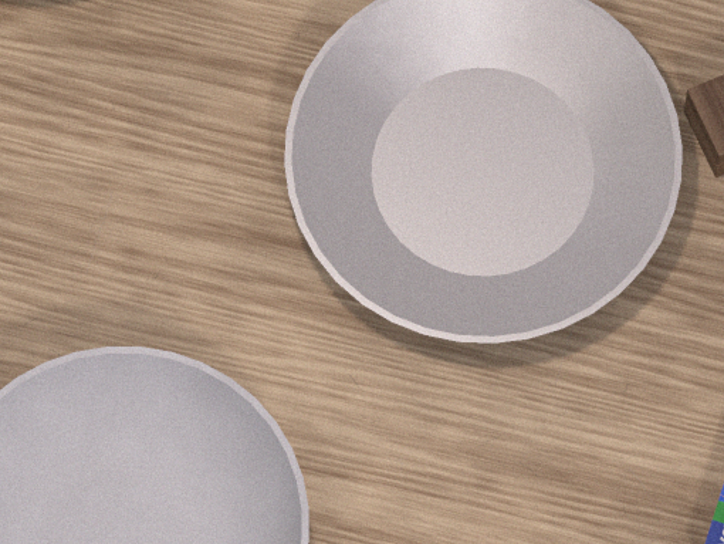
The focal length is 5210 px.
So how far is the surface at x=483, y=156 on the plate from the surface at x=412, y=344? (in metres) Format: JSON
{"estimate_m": 0.09}
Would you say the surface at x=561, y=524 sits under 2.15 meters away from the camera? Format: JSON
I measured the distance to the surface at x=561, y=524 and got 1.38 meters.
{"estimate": true}
